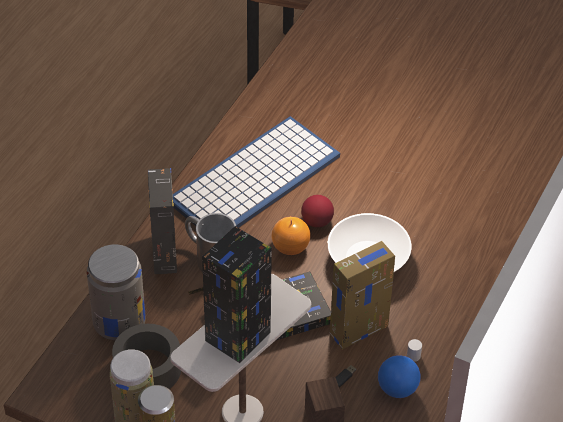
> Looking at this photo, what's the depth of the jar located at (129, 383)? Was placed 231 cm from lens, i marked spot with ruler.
231 cm
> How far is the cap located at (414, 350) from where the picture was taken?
Roughly 250 cm
